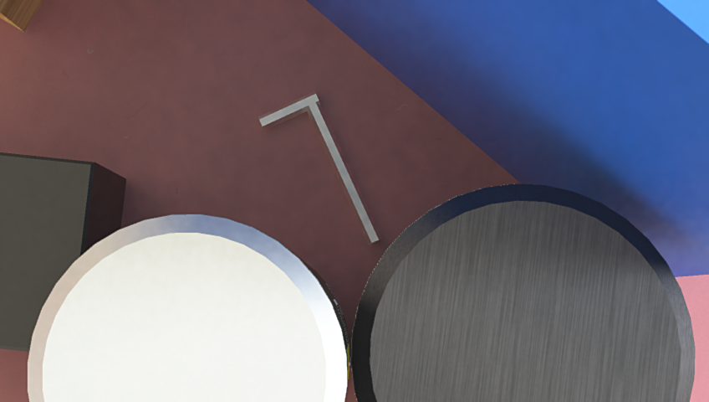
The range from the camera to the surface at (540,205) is 29.7 centimeters.
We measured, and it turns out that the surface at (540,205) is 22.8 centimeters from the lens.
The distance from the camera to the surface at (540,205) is 22.8 centimeters.
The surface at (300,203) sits 31.3 centimeters from the camera.
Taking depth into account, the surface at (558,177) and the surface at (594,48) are 9.8 centimeters apart.
